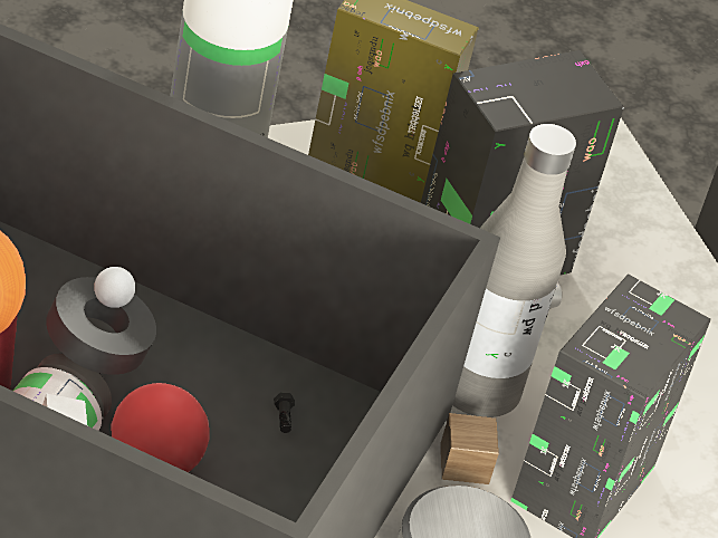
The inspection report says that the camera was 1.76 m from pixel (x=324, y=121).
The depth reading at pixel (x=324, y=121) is 1.76 m.
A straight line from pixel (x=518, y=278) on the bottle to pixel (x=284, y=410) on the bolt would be 0.19 m long.
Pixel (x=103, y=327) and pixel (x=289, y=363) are 0.13 m apart.
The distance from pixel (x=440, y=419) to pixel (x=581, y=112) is 0.24 m.
